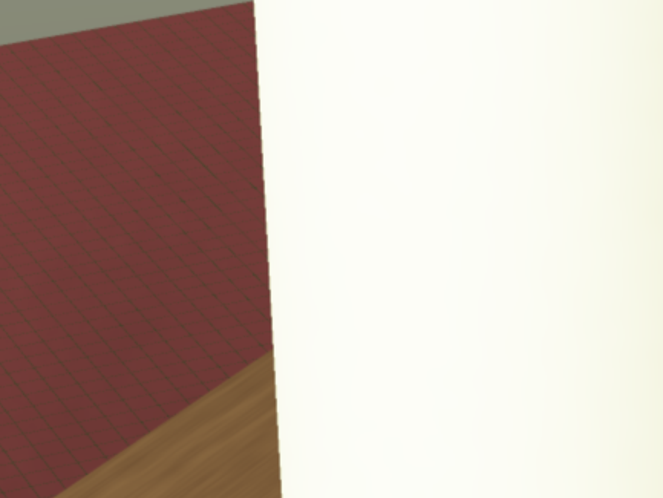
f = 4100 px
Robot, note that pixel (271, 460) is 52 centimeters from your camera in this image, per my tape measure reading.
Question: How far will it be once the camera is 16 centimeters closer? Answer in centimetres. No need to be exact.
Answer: That comes to 36 centimeters.

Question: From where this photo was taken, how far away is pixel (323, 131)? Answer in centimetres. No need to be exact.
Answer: The camera is 42 centimeters from pixel (323, 131).

